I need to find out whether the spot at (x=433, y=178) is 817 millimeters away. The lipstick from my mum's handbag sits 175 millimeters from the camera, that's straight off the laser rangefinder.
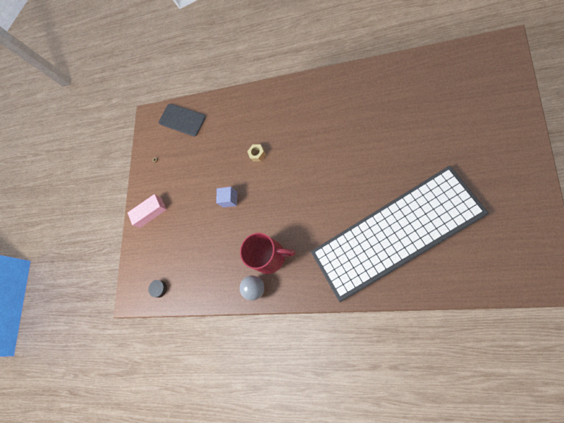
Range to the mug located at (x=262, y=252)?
975 millimeters

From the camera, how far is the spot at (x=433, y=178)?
885 millimeters

